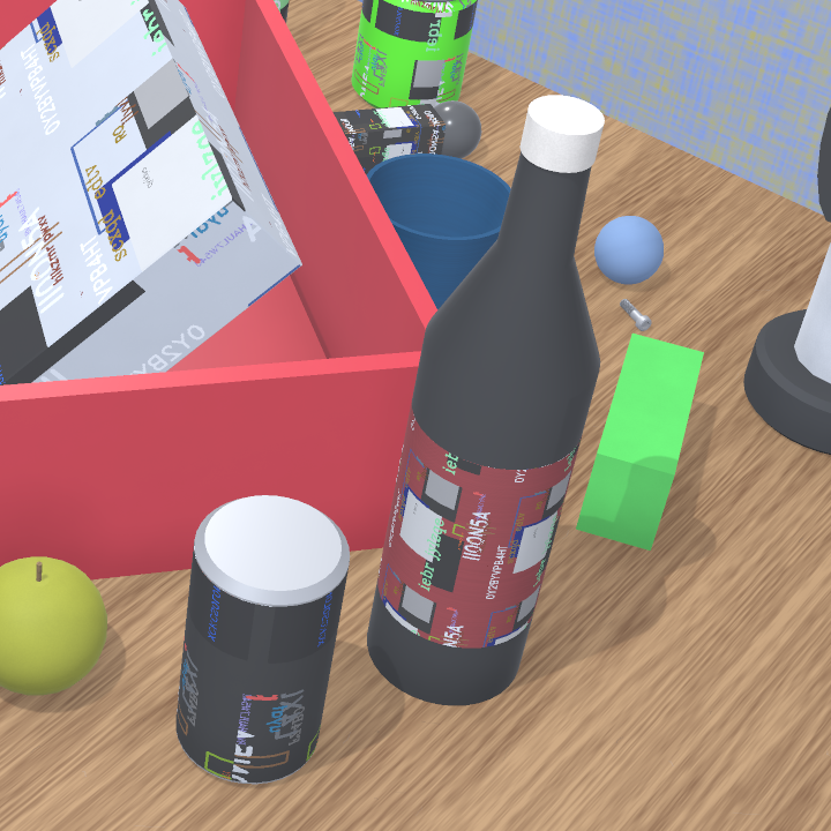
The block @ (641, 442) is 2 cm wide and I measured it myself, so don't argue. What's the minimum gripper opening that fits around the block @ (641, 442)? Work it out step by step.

True size ≈ 2.0 cm (given)
Answer: 2.0 cm
